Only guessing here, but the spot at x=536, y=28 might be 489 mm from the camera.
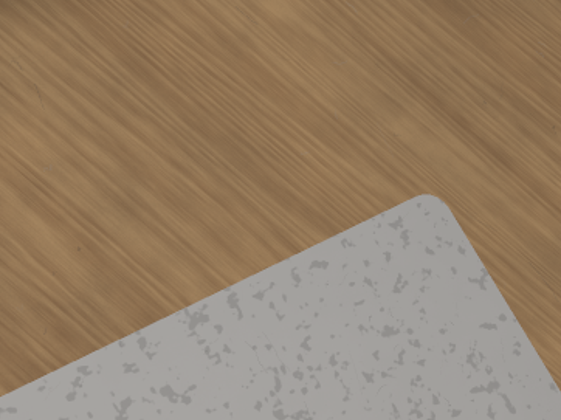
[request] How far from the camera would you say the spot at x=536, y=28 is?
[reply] 555 mm
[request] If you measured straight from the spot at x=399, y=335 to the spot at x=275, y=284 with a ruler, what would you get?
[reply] 72 mm
